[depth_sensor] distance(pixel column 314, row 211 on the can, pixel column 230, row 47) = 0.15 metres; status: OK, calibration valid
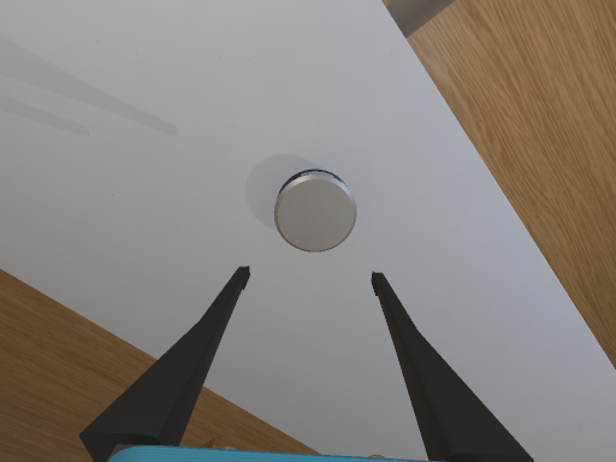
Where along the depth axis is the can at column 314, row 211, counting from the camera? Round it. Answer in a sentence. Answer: The camera is 0.23 metres from the can at column 314, row 211.
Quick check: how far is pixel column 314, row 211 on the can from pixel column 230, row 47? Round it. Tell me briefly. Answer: Straight line: 0.15 metres.
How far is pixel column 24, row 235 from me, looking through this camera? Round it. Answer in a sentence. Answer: The depth is 0.27 metres.
